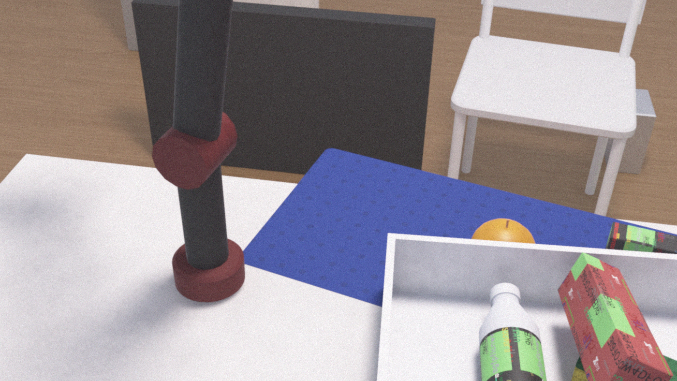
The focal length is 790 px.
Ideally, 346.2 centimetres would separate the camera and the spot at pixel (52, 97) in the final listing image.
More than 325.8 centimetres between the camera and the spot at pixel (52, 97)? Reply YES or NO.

NO

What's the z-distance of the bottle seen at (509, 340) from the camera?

70.4 centimetres

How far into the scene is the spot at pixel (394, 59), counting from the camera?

217 centimetres

